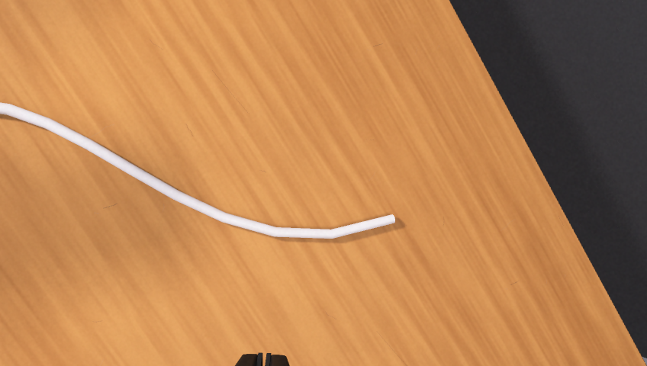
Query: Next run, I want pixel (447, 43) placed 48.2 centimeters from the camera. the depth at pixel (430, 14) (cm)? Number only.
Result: 34.4
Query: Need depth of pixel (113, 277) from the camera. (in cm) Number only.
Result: 27.7
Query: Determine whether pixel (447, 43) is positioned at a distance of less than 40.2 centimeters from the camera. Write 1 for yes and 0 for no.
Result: 1
